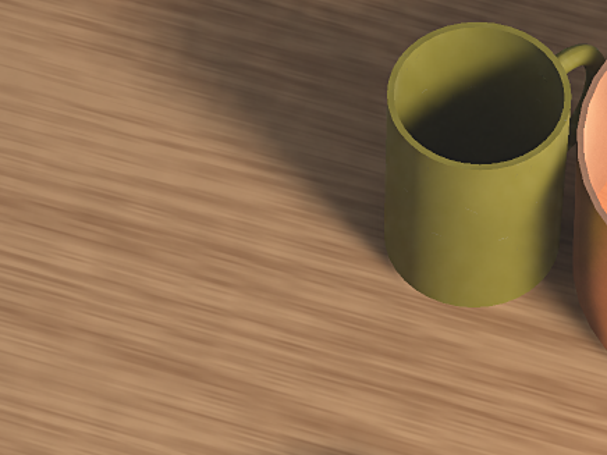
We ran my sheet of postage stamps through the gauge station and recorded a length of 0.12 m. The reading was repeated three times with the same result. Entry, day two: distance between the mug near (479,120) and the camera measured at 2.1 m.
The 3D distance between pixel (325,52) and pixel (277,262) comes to 0.13 m.
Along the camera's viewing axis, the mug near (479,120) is 2.1 m out.
